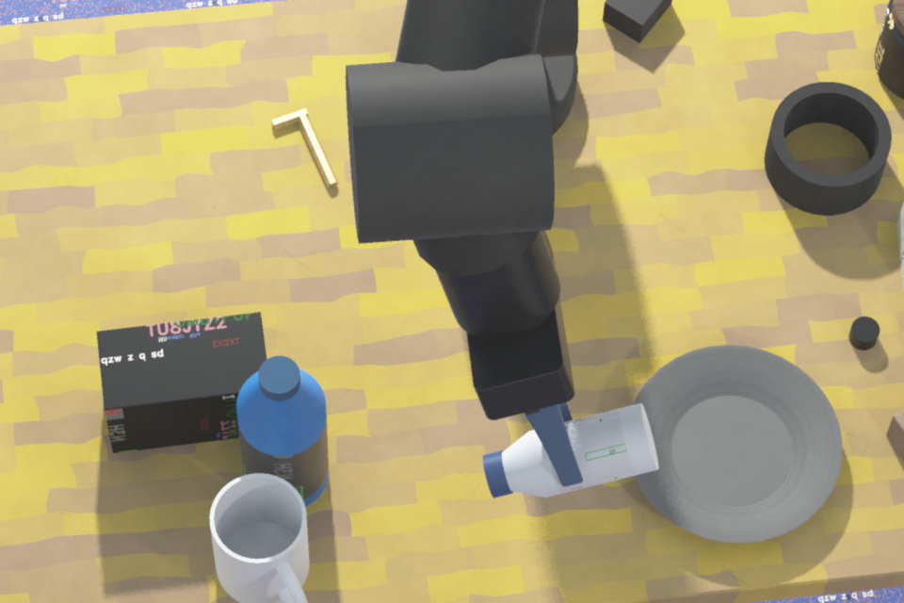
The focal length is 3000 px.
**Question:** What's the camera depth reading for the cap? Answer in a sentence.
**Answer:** The distance from the camera to the cap is 2.34 meters.

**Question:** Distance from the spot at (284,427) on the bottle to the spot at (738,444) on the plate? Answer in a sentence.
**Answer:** The 3D distance between the spot at (738,444) on the plate and the spot at (284,427) on the bottle comes to 0.37 meters.

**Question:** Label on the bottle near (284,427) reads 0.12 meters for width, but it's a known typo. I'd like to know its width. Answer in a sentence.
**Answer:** The width across the bottle near (284,427) works out to 0.06 meters.

